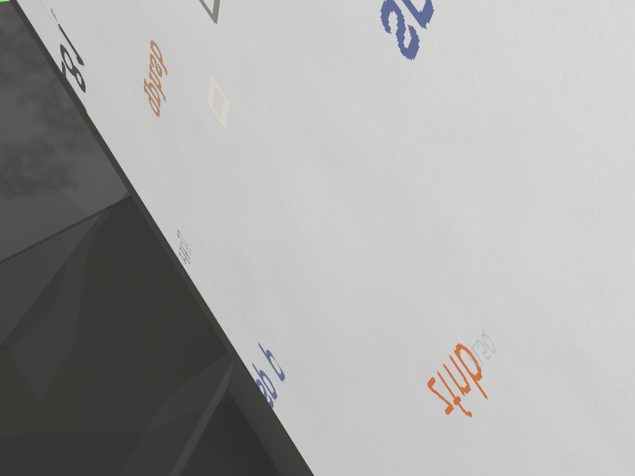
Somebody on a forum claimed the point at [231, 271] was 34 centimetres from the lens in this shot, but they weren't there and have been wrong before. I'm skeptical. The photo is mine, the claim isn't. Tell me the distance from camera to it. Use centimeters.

~33.5 centimetres

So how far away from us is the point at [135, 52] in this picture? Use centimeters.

~31.6 centimetres

